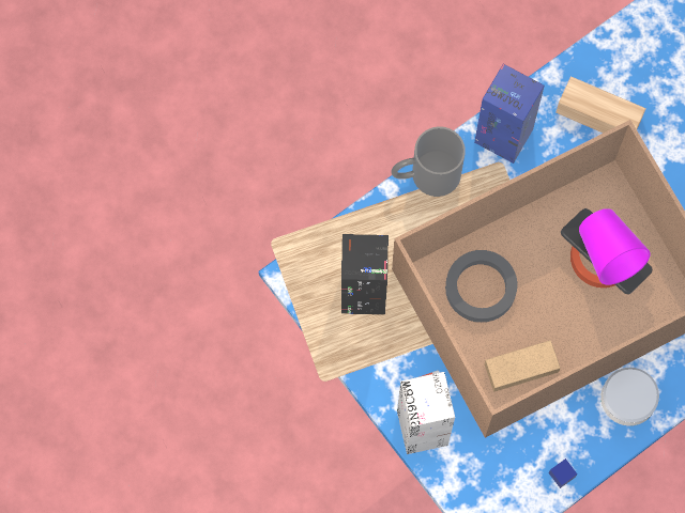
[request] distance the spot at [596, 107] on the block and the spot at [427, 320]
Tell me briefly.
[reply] Somewhere around 1.4 feet.
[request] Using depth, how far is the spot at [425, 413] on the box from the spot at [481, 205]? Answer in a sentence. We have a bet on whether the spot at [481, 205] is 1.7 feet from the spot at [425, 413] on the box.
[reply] The distance is about 1.2 feet.
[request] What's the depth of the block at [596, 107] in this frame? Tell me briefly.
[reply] Roughly 10.9 feet.
